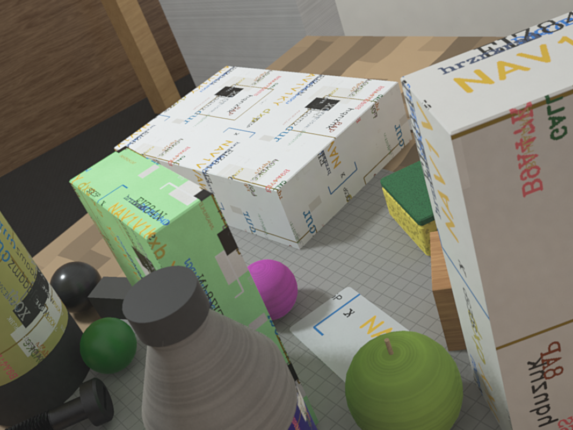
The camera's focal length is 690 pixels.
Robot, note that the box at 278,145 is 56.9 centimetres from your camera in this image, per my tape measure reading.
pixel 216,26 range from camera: 213.1 centimetres
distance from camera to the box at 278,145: 56.9 centimetres
